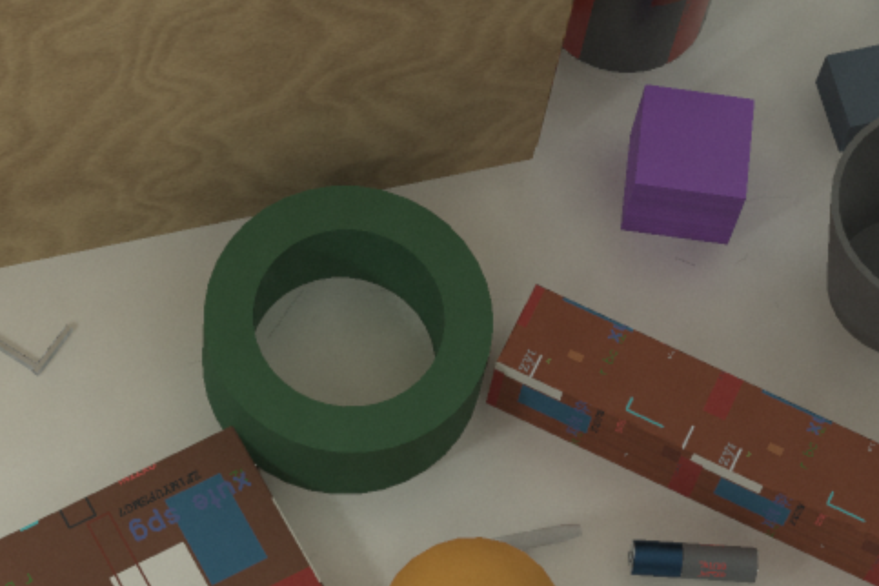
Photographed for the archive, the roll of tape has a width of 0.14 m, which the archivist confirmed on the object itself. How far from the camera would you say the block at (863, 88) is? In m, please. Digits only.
1.7
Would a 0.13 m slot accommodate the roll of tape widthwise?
no
